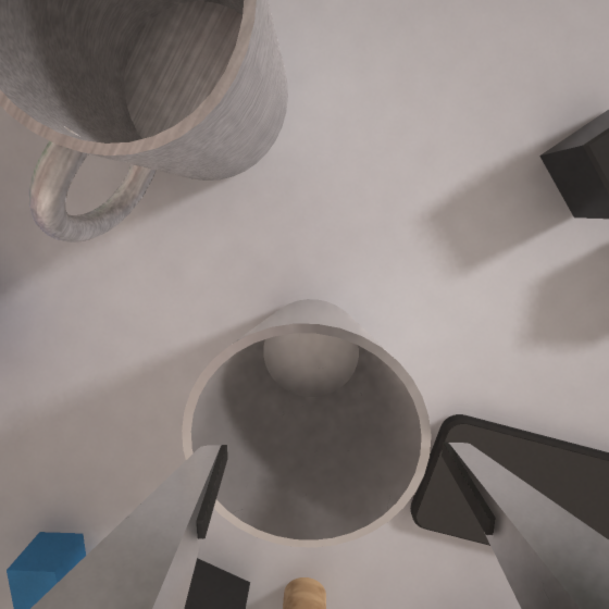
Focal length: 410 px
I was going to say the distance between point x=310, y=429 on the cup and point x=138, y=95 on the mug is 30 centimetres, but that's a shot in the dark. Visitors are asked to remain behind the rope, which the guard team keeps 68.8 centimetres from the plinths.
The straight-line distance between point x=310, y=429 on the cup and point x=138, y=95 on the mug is 17.4 centimetres.
